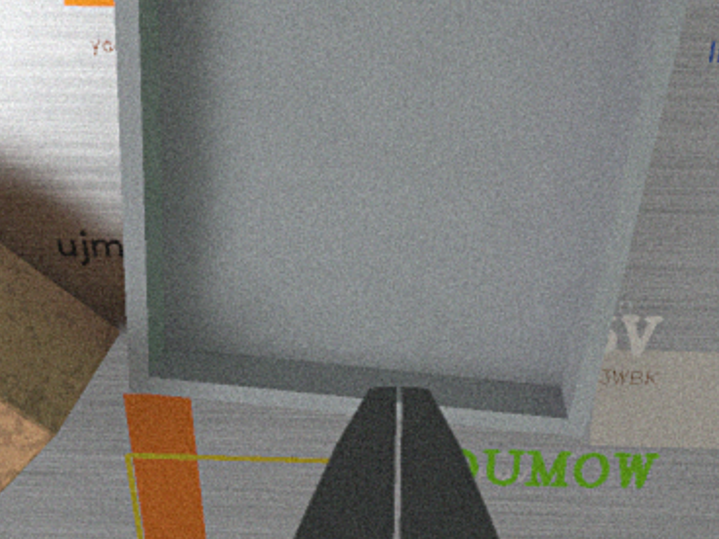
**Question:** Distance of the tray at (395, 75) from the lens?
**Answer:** 24.5 centimeters

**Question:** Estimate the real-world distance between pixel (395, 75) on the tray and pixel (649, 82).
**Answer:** 7.1 centimeters

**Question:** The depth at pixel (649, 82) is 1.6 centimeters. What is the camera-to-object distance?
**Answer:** About 22.3 centimeters, going by the photo. Is 1.6 centimeters a typo?

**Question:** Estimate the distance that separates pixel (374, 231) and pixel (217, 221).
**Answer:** 4.9 centimeters

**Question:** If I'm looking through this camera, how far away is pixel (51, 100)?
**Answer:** 26 centimeters

